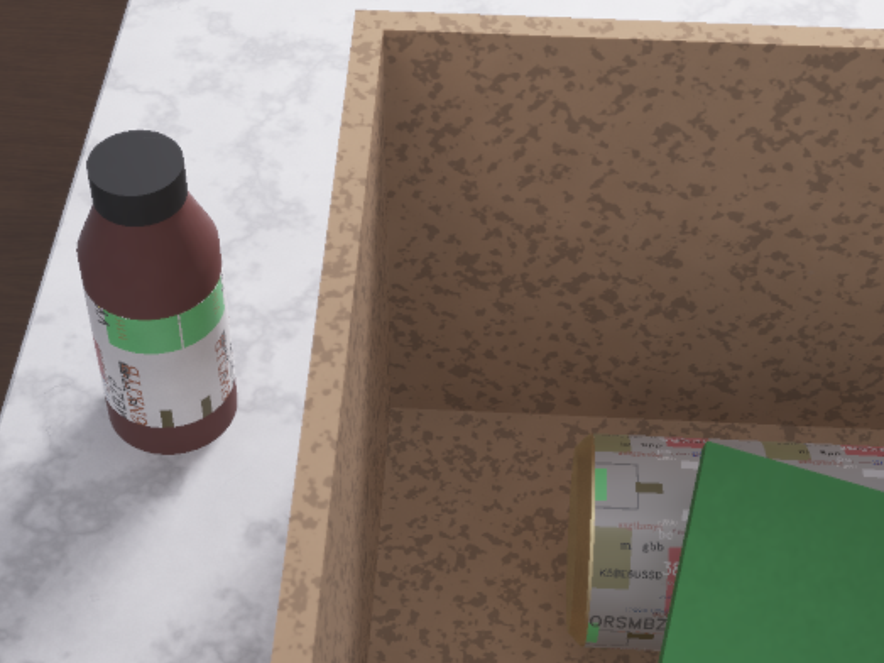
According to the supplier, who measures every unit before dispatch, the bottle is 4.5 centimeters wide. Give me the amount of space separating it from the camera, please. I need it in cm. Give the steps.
True size = 4.5 cm (from the question)
Edges: (86, 304), (224, 279)
Size in pixels = √((224 − 86)² + (304 − 279)²) = 140 px
Focal length ≈ 1880 px
Depth = focal length × true size / size in pixels = 1880 × 4.5 / 140 = 60.4 cm
